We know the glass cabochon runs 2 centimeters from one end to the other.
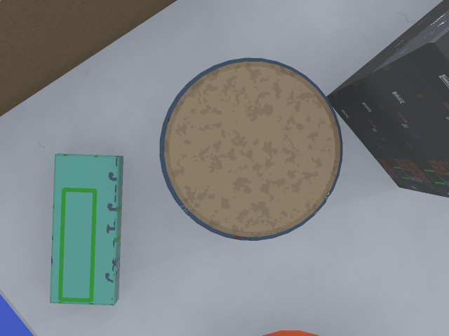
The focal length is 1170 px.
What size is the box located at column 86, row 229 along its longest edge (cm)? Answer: ~6.9 centimeters
